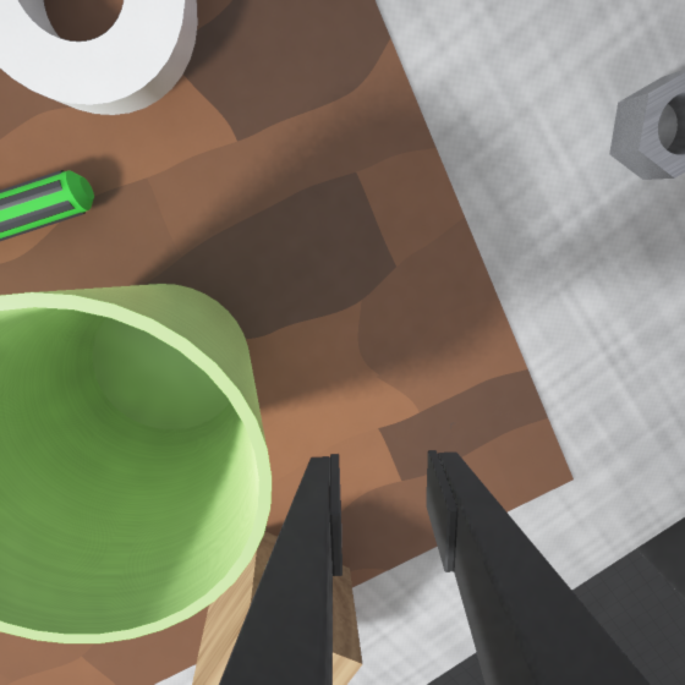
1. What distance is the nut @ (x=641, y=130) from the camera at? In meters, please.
0.167
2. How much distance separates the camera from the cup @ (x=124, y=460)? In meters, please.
0.175
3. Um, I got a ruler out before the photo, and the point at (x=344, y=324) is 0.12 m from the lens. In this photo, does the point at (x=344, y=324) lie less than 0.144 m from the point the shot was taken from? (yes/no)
Yes.
